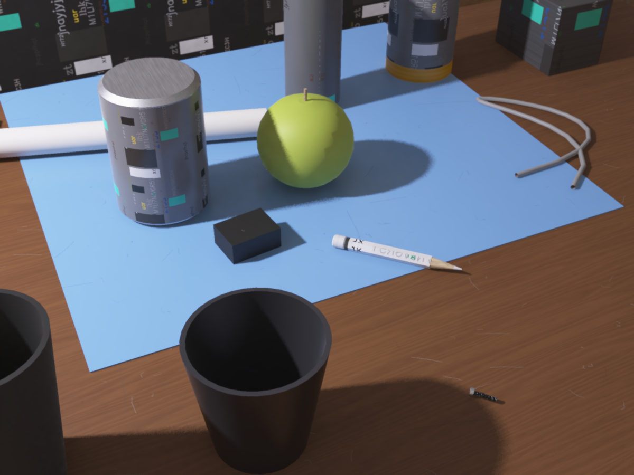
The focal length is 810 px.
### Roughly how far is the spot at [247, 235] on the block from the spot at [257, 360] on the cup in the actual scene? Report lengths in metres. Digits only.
0.14

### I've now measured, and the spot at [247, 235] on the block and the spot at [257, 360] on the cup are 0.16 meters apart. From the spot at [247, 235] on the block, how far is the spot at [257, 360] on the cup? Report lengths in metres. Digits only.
0.16

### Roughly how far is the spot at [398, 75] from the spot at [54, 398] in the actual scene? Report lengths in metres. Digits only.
0.62

